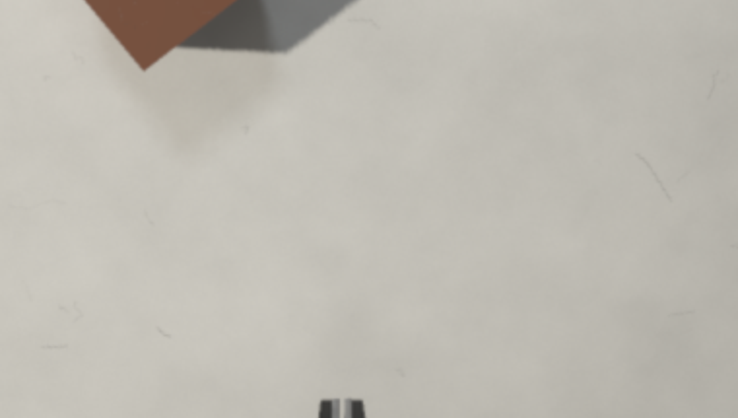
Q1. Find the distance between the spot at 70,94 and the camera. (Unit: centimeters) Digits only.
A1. 28.8

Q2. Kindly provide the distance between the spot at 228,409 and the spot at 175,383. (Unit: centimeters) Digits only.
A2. 2.1

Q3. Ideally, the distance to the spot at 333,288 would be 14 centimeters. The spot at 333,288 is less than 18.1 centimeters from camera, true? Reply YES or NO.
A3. NO

